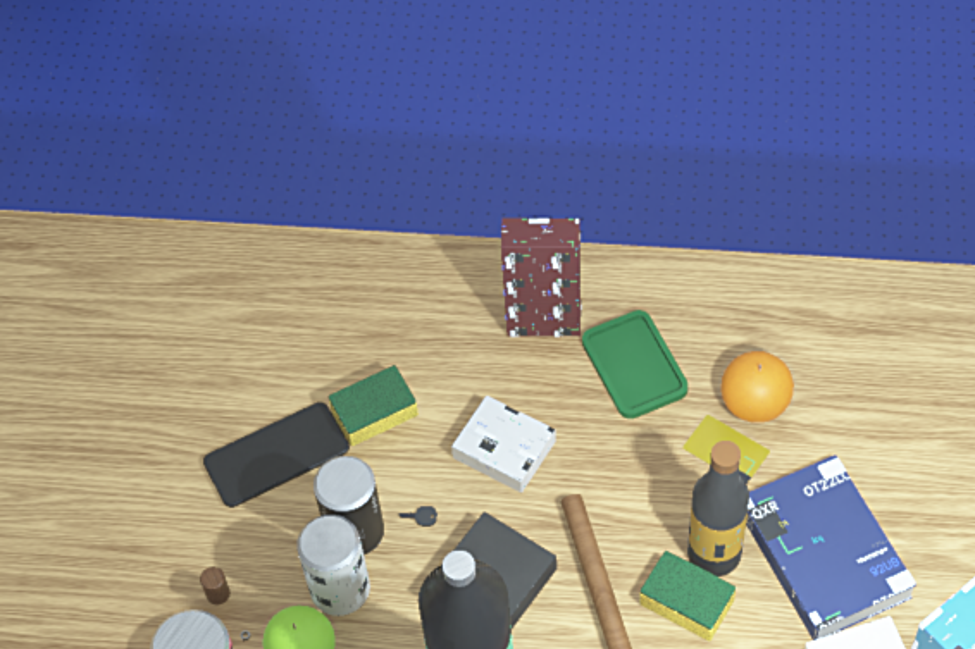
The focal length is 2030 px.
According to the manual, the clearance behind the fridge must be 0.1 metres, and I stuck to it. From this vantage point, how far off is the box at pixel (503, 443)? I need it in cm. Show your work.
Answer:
Actual span ≈ 9.6 cm
Opposite edges: (466, 425), (540, 462)
Apparent span = sqrt((540 - 466)^2 + (462 - 425)^2) = 83 px
Distance = focal length * actual span / apparent span = 2030 * 9.6 / 83 = 234.8 cm
